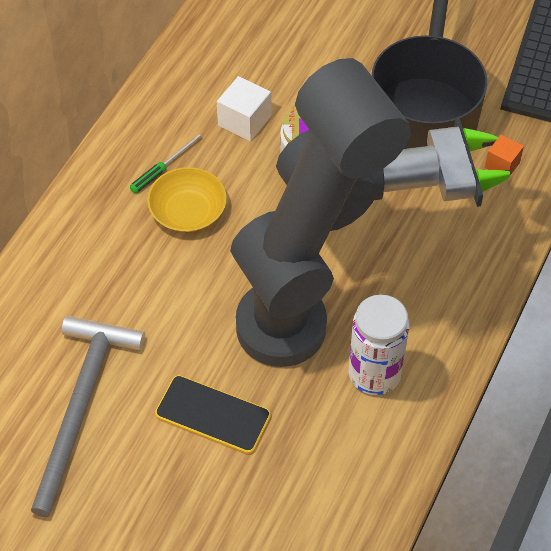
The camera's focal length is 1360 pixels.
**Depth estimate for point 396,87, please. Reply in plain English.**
Roughly 6.9 feet from the viewpoint.

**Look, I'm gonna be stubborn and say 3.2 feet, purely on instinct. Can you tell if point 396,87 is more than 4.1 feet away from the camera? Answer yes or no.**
yes

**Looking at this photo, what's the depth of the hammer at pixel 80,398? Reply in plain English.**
5.8 feet.

